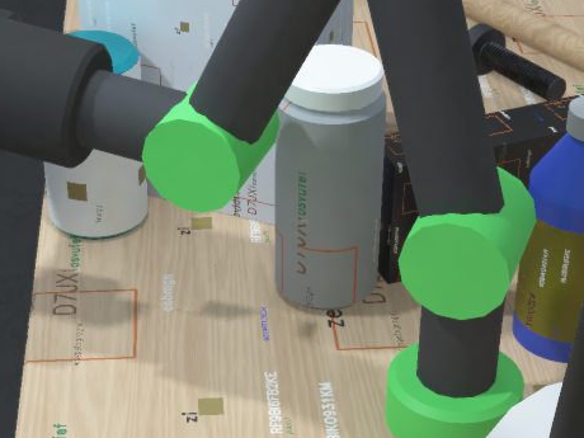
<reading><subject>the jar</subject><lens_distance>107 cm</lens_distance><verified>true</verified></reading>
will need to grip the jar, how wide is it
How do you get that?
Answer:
Depth ≈ 107.0 cm (given)
Opposite edges: (276, 174), (381, 180)
Span in pixels = √((381 - 276)² + (180 - 174)²) = 105 px
Focal length ≈ 1450 px
Physical span = depth × span in pixels / focal length = 107.0 × 105 / 1450 = 7.7 cm
